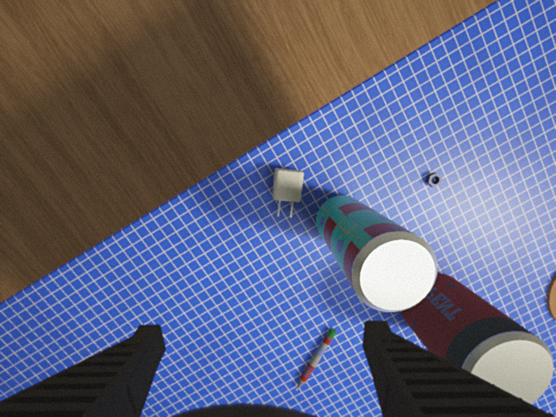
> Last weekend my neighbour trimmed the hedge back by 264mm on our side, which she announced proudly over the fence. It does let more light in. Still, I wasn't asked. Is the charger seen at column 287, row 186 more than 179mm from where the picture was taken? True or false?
True
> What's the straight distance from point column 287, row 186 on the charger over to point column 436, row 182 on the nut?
157mm
